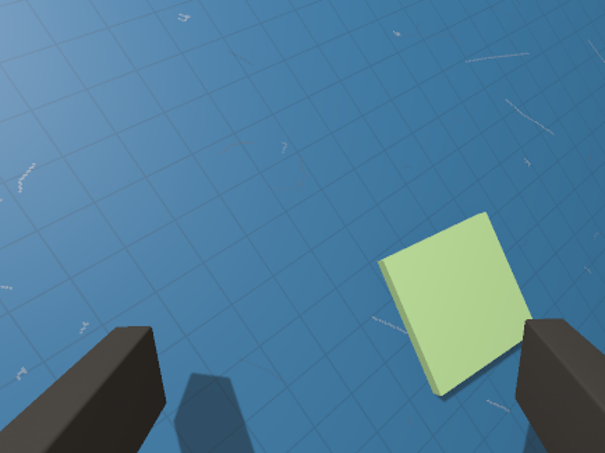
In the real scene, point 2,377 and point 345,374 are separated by 9.9 centimeters, point to point.
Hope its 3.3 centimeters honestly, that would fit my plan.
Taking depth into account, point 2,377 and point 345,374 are 9.9 centimeters apart.
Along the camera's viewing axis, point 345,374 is 13.6 centimeters out.
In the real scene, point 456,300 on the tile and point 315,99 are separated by 9.6 centimeters, point to point.
